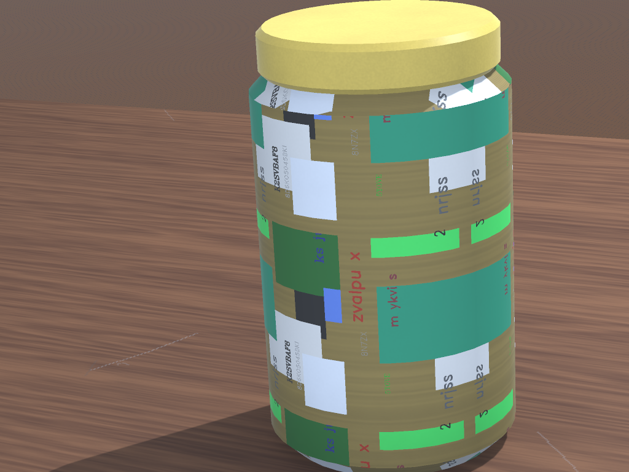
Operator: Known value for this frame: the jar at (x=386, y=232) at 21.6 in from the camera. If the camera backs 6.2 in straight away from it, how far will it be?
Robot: 27.8 in
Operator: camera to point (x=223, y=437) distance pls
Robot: ~24.8 in
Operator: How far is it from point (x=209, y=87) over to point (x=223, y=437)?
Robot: ~168.7 in
